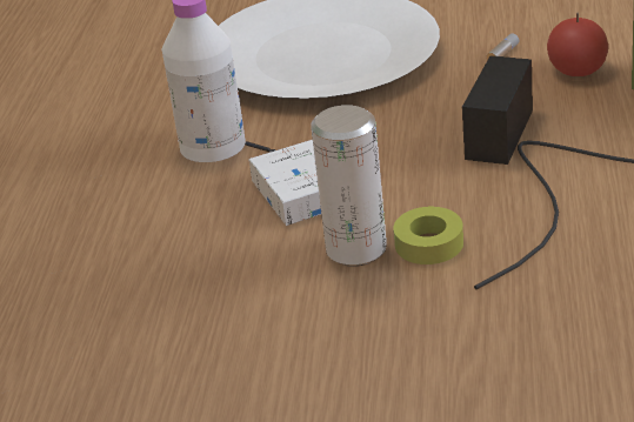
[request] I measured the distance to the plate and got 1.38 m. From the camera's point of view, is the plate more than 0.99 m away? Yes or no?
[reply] yes
